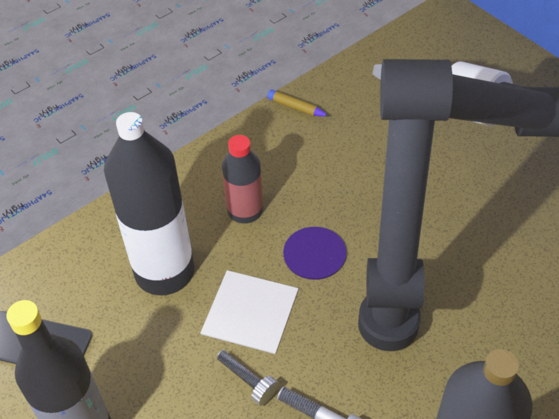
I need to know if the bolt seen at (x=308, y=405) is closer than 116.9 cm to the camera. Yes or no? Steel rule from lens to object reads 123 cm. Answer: No
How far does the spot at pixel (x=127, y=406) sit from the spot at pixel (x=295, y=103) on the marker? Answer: 66 cm
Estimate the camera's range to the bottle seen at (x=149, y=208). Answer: 120.9 cm
